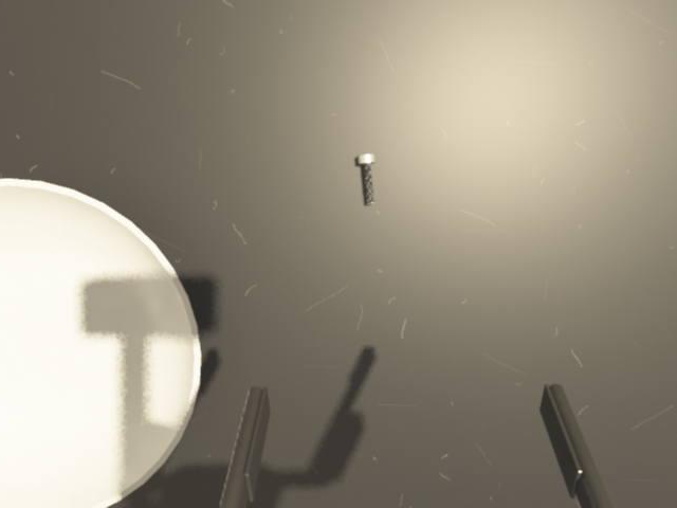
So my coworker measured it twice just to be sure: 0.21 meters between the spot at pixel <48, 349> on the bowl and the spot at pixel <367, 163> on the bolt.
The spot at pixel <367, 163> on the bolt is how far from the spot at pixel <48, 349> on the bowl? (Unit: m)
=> 0.21 meters
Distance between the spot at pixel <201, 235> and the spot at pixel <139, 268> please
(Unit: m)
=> 0.038 meters
